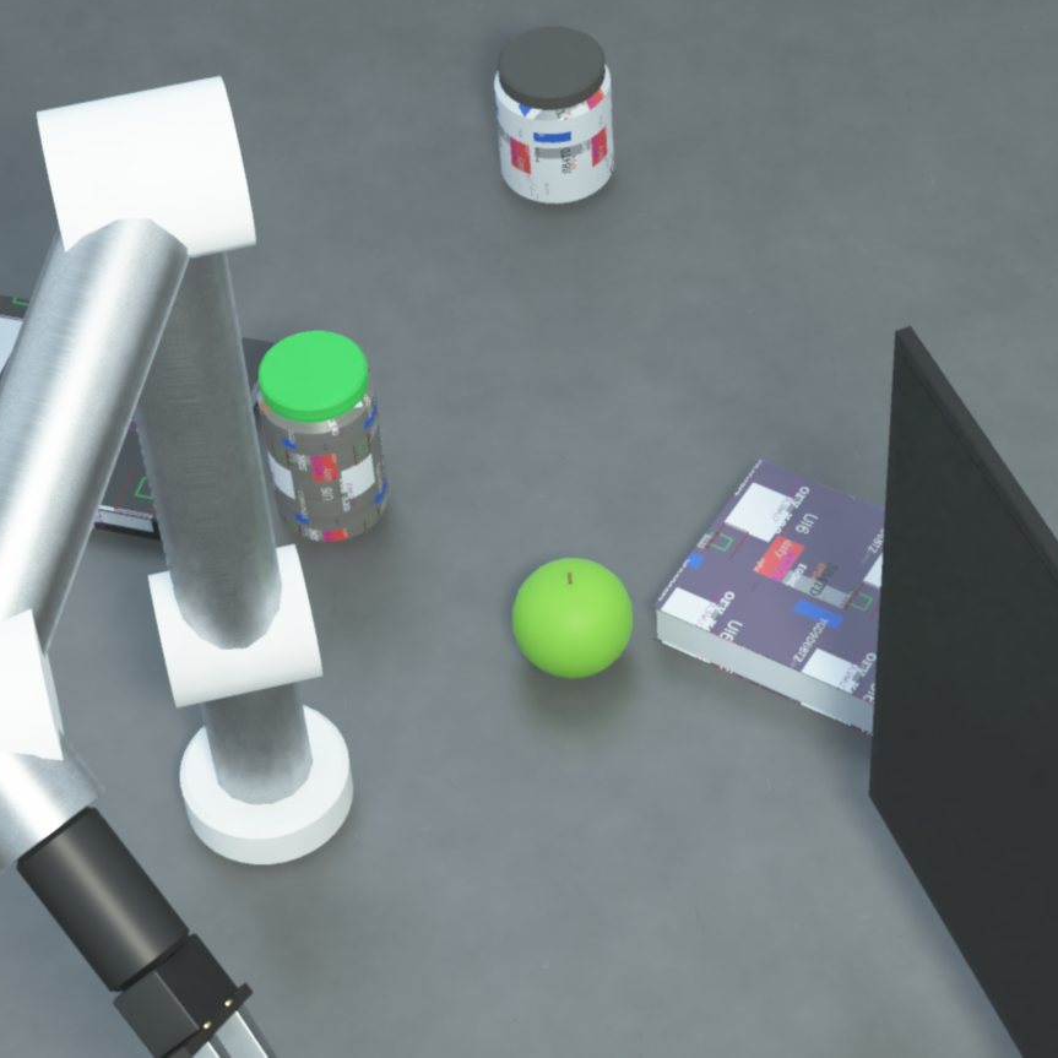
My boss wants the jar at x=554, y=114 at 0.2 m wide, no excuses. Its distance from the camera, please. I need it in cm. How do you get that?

Physical size ~ 7.9 cm
Opposite edges: (497, 118), (610, 111)
Size in pixels = sqrt((610 - 497)**2 + (118 - 111)**2) = 113 px
Focal length ~ 3050 px
Depth = focal length * physical size / size in pixels = 3050 * 7.9 / 113 = 213.2 cm
